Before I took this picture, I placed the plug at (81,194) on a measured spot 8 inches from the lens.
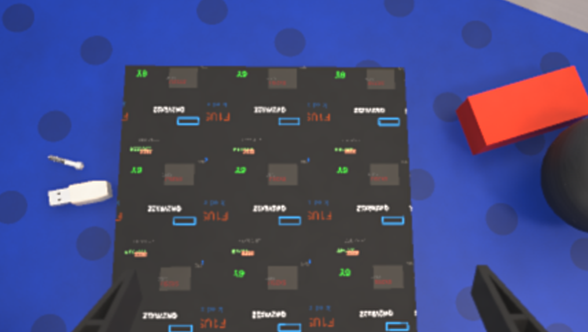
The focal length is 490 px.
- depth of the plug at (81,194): 8 inches.
